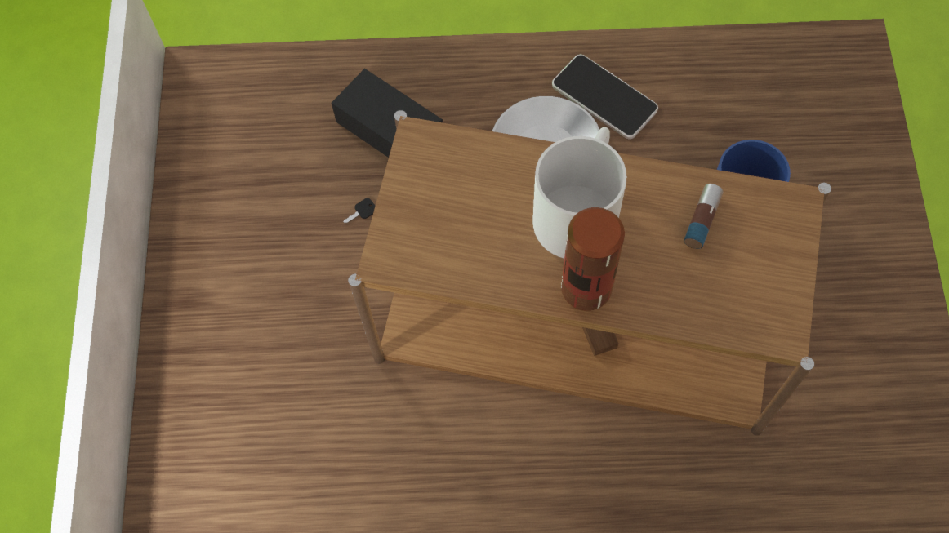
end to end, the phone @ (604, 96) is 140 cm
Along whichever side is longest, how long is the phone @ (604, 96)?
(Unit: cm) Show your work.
140 cm can't be right, so I'll go by the picture.
Distance from the camera: about 149.0 cm
Edges: (564, 68), (645, 124)
Apparent size = sqrt((645 - 564)^2 + (124 - 68)^2) = 98 px
Focal length: about 1080 px
Actual size = distance from the camera * apparent size / focal length = 149.0 * 98 / 1080 = 13.5 cm
